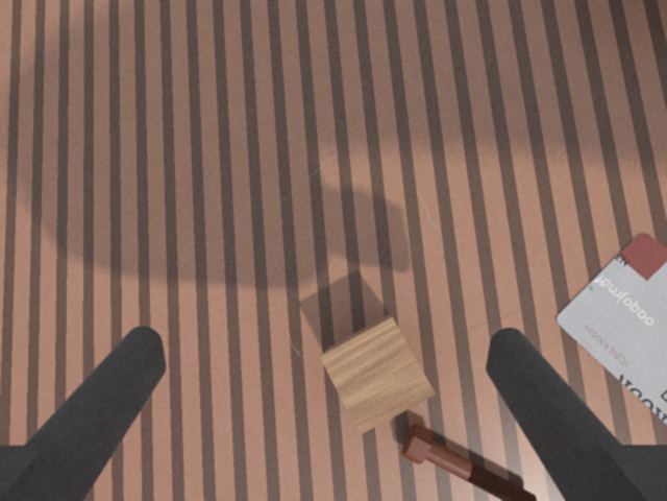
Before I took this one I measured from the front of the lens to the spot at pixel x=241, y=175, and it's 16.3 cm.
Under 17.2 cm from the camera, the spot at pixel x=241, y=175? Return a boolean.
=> True
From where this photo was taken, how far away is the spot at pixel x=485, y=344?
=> 14.3 cm.
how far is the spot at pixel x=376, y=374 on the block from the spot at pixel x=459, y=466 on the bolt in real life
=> 4.7 cm.
